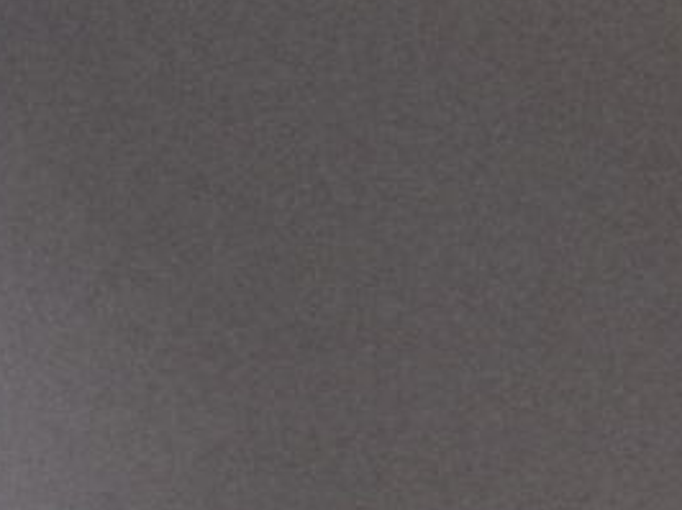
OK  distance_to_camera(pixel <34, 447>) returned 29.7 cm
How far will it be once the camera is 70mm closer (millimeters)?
227mm.
